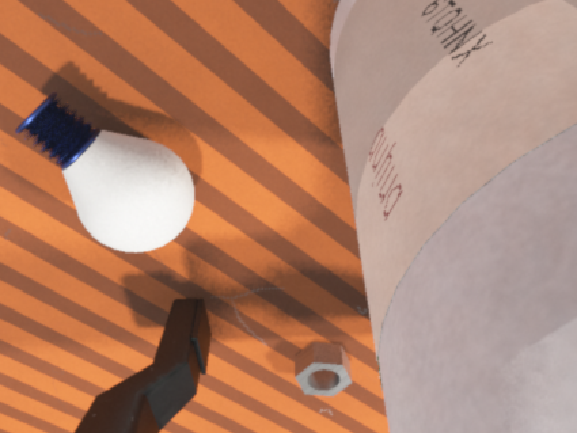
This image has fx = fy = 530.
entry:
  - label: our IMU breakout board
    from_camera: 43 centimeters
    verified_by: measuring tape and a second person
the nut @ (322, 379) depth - 17.6 centimeters
